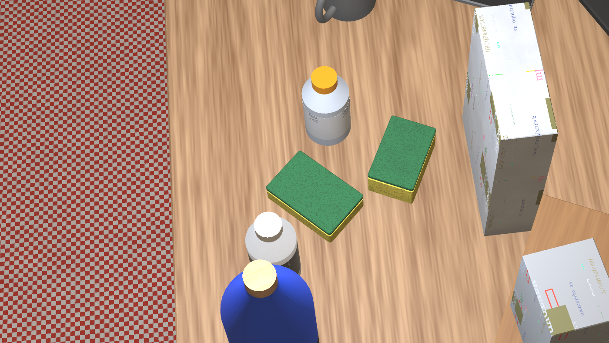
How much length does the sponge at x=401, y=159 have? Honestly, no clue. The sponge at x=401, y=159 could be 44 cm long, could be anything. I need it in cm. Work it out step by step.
Depth ≈ 145.3 cm
Edge pixels: (387, 196), (415, 122)
Span in the image = sqrt((415 - 387)^2 + (196 - 122)^2) = 79 px
Focal length ≈ 1240 px
Actual span = depth * span in the image / focal length = 145.3 * 79 / 1240 = 9.3 cm
